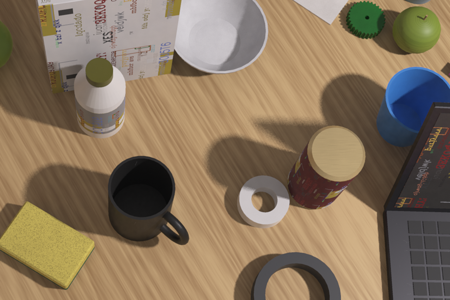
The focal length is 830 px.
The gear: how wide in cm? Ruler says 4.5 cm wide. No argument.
4.5 cm
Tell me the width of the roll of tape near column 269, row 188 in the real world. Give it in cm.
5.4 cm
